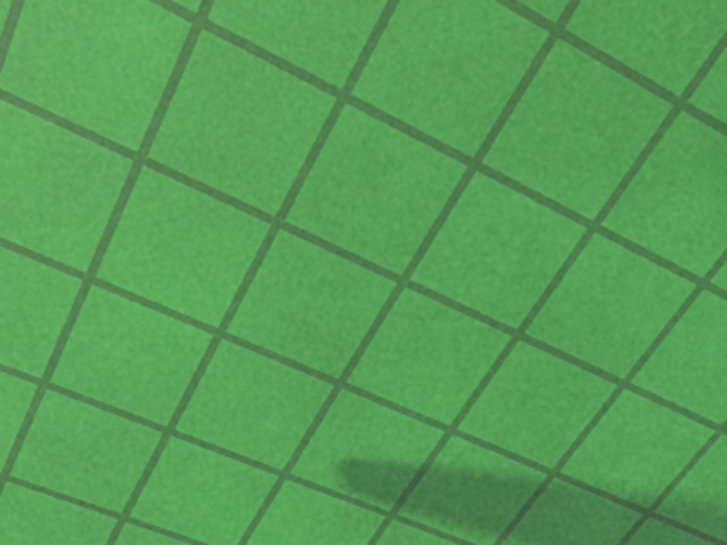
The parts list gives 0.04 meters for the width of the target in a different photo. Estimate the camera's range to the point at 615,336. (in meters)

About 0.149 meters

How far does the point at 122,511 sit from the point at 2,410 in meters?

About 0.035 meters

